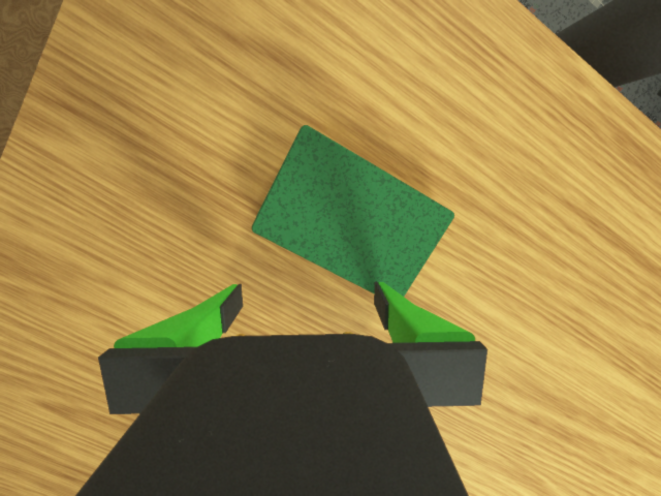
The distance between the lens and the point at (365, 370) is 7 cm.
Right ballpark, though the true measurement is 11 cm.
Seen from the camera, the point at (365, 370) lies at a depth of 11 cm.
